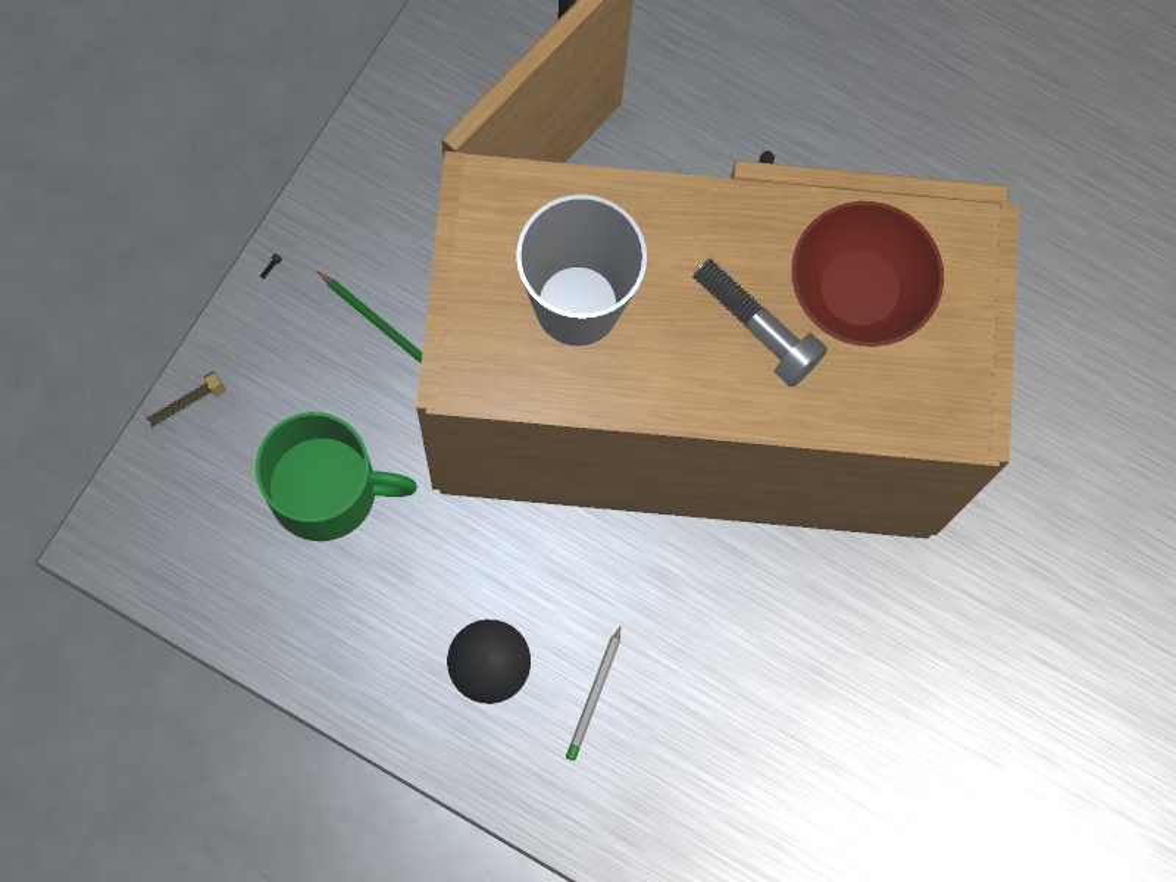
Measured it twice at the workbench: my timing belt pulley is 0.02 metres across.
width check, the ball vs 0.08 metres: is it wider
No.

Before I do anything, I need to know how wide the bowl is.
The width across the bowl works out to 0.11 metres.

